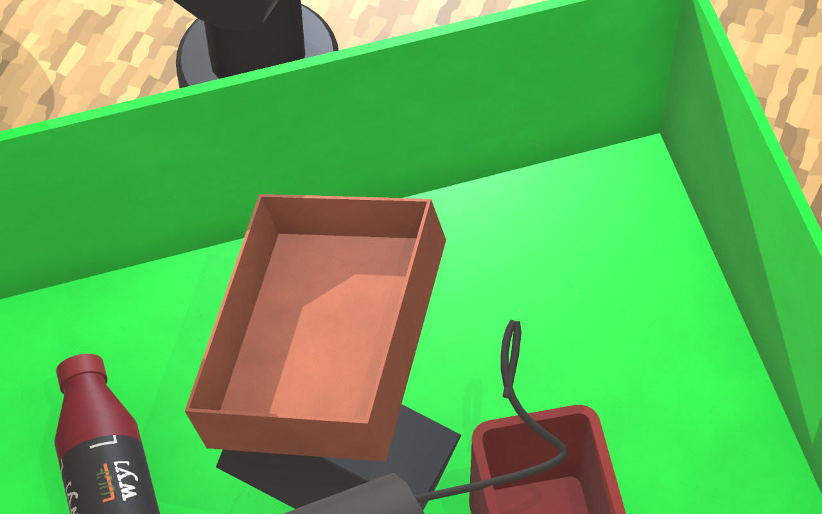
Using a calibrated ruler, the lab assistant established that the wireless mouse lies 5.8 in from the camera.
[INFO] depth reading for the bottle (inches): 47.6
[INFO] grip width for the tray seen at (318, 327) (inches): 4.6
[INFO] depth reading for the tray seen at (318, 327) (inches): 46.9
